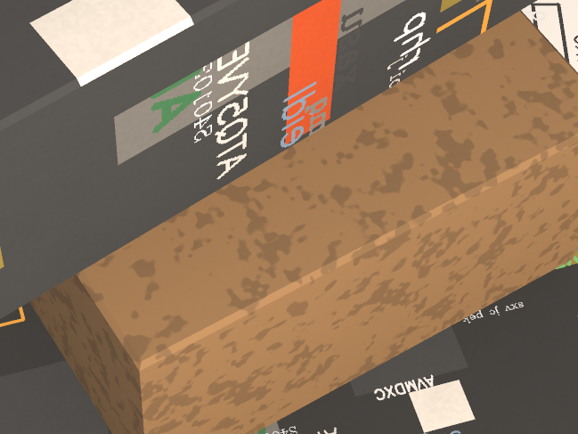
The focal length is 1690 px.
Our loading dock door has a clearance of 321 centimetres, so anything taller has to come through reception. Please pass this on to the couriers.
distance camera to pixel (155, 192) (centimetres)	23
